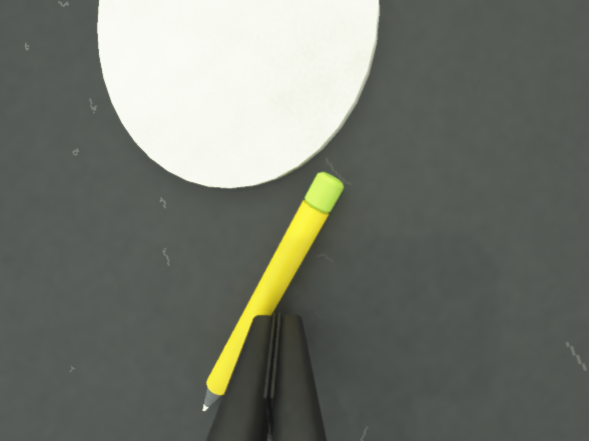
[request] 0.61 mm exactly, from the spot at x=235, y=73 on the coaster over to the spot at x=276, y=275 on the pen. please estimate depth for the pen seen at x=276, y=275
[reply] 97 mm
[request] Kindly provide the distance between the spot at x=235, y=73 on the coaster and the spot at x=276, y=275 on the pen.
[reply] About 59 mm, going by the photo. Is 0.61 mm a typo?
